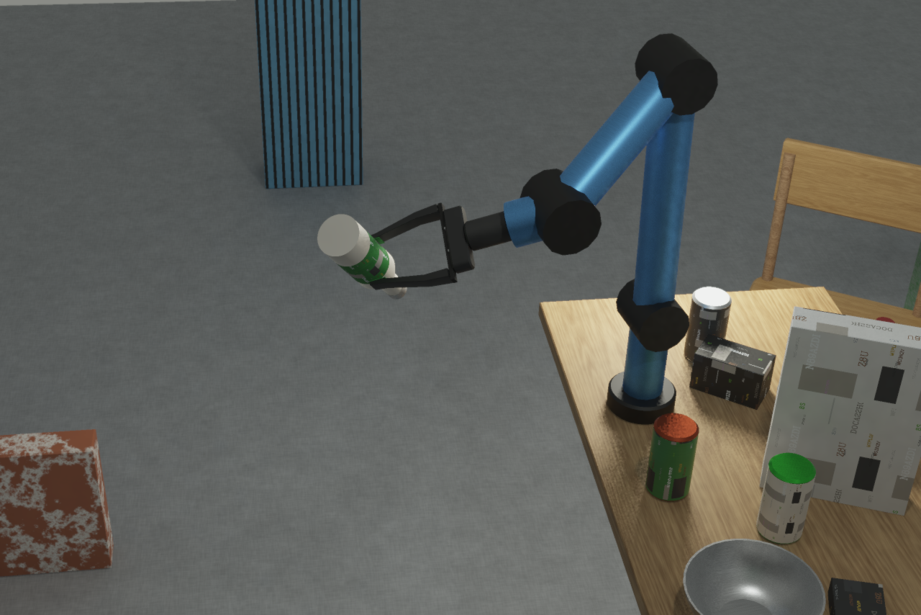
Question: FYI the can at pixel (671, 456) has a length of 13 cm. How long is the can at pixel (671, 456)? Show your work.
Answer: Real span = 13.0 cm, as given
Answer: 13.0 cm
